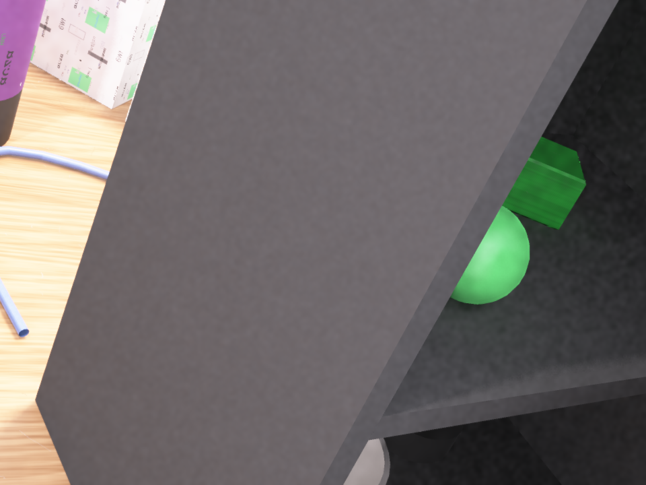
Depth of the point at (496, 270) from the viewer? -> 37 cm
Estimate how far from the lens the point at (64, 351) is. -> 49 cm
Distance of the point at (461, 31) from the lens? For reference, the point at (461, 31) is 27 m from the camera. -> About 27 cm, going by the photo. Is 27 m a typo?
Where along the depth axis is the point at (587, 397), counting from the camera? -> 38 cm
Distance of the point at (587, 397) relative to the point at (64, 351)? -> 24 cm
